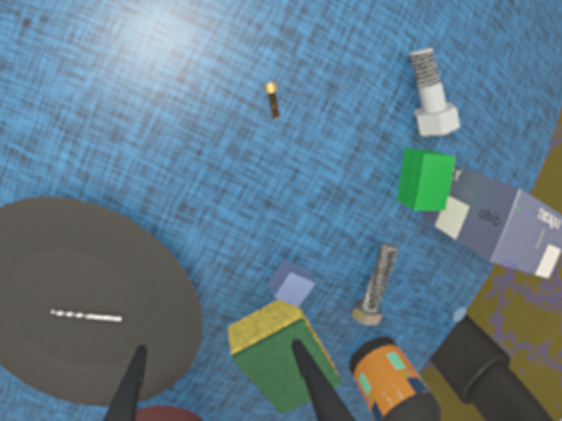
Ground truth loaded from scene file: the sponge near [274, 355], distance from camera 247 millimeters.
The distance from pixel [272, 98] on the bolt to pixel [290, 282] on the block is 127 millimeters.
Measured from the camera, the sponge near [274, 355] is 247 millimeters away.
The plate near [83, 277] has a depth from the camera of 227 millimeters.
